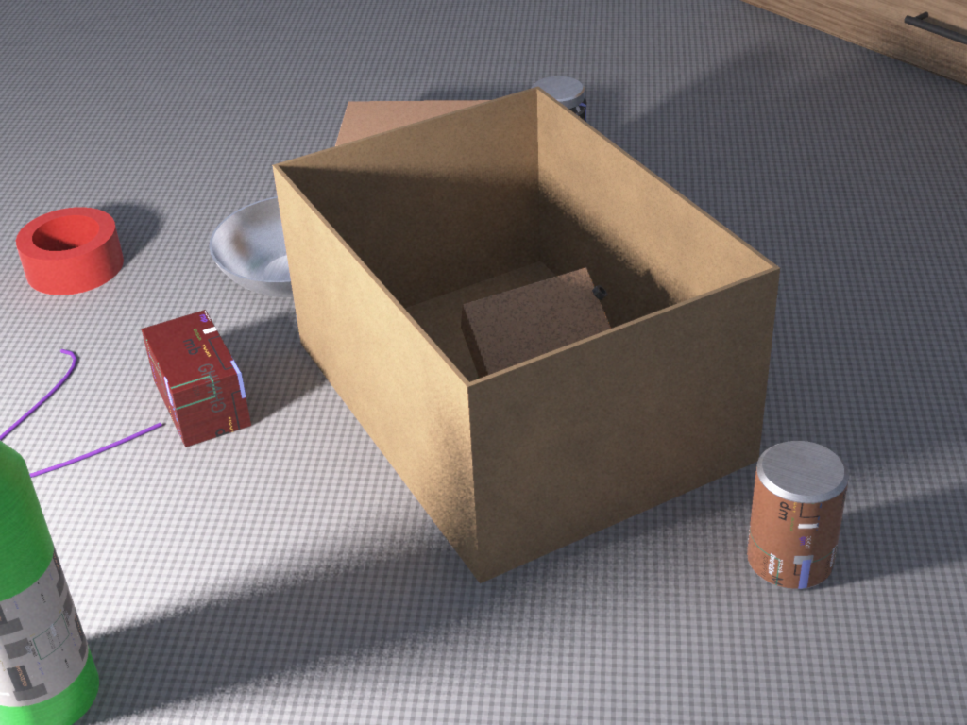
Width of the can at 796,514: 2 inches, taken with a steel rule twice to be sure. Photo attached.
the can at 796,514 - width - 2 inches.
